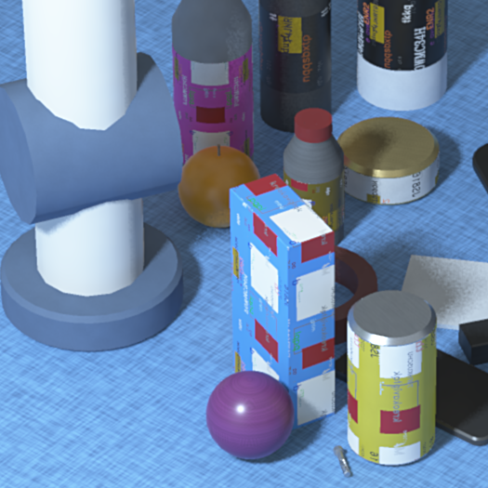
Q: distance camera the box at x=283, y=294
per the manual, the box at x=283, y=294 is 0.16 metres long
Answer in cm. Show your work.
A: Real size: about 16.0 cm, as given
Endpoints: (281, 178), (285, 387)
Apparent size = sqrt((285 - 281)^2 + (387 - 178)^2) = 209 px
Focal length: about 4280 px
Distance from the camera = focal length * real size / apparent size = 4280 * 16.0 / 209 = 327.7 cm
